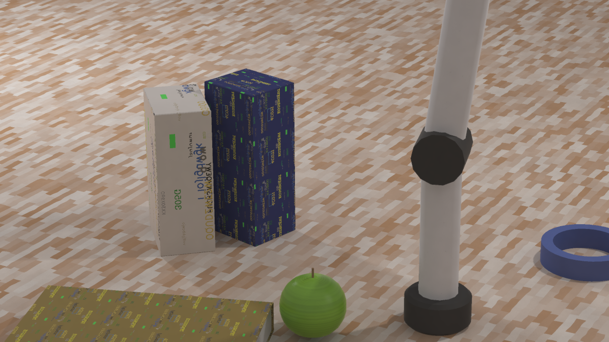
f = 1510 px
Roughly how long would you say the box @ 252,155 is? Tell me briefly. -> Approximately 20 cm.
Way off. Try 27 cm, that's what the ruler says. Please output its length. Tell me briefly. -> That's given as 27 cm.
